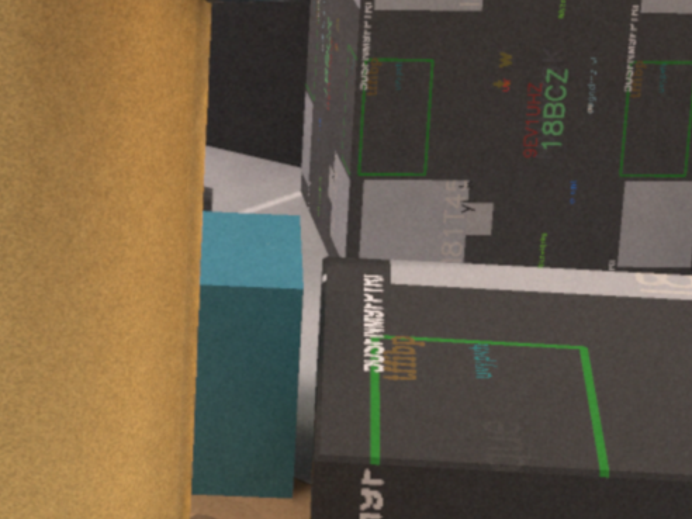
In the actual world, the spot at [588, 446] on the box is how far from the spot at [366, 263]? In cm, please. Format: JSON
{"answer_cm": 8.5}

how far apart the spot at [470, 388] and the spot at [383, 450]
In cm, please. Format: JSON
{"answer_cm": 3.1}

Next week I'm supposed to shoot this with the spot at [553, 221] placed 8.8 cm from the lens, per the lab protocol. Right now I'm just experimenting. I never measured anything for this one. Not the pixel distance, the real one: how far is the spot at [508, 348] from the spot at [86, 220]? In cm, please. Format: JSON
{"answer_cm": 18.1}

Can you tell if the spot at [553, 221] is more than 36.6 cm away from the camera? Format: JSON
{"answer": true}

